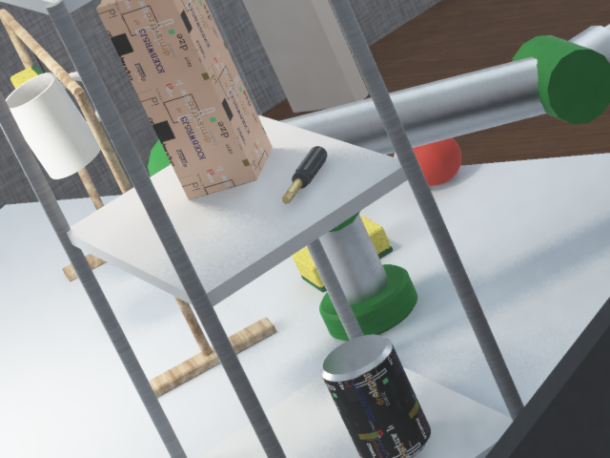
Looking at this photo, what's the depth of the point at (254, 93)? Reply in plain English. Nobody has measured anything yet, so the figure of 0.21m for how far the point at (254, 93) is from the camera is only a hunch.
The point at (254, 93) has a depth from the camera of 5.4m.
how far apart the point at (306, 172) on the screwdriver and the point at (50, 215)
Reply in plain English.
Measured in 3D, the distance from the point at (306, 172) on the screwdriver to the point at (50, 215) is 0.29m.
